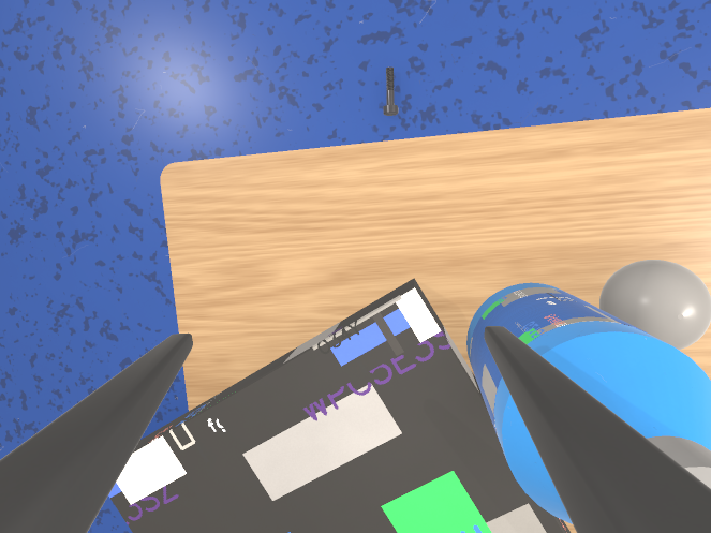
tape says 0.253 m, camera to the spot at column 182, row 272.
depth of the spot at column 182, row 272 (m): 0.253
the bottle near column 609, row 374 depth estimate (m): 0.122
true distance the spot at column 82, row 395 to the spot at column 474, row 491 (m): 0.236
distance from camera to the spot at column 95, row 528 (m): 0.281
